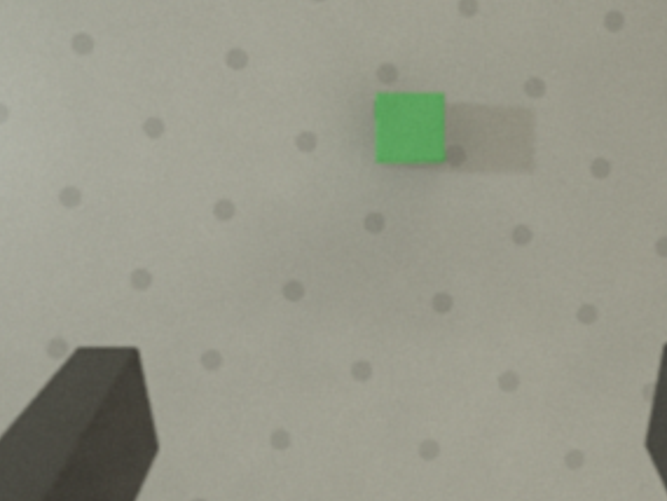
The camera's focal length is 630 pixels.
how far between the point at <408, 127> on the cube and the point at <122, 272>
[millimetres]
~105 millimeters.
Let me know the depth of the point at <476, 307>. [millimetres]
~210 millimeters.
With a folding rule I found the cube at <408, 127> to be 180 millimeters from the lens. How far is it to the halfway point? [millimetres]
90 millimeters.
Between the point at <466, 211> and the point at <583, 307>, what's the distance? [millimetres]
~50 millimeters.
